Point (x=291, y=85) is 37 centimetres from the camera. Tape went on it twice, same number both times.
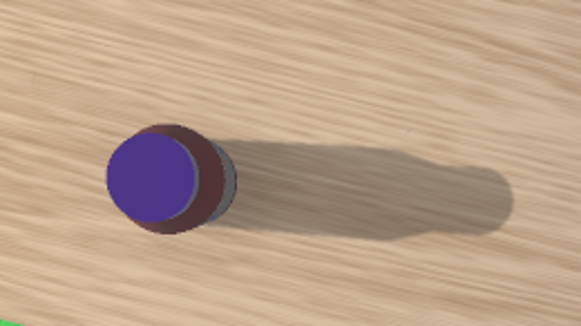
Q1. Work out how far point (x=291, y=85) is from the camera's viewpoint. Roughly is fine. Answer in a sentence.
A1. Seen from the camera, point (x=291, y=85) lies at a depth of 37 centimetres.

